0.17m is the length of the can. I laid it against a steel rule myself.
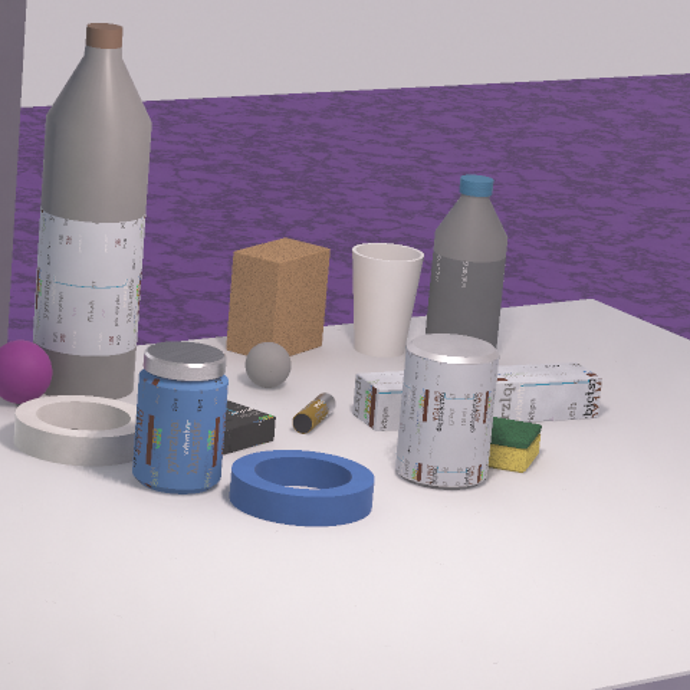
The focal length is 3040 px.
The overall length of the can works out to 0.17m.
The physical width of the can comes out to 0.1m.
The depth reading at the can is 3.28m.
